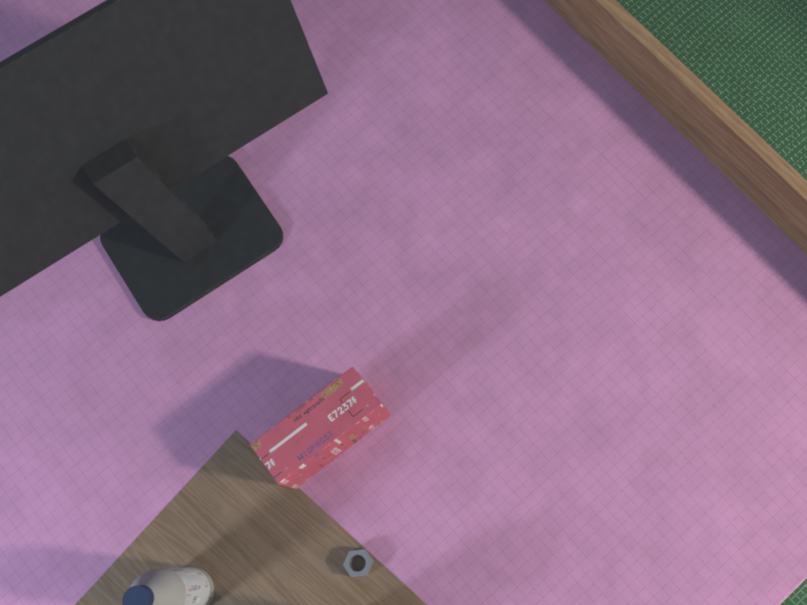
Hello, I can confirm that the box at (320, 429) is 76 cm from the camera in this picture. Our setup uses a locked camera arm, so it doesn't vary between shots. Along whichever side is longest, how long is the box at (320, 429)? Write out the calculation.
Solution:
Depth = 76.0 cm, as given
Opposite edges: (268, 470), (372, 390)
Apparent size = √((372 − 268)² + (470 − 390)²) = 131 px
Focal length ≈ 860 px
Actual size = depth × apparent size / focal length = 76.0 × 131 / 860 = 11.6 cm
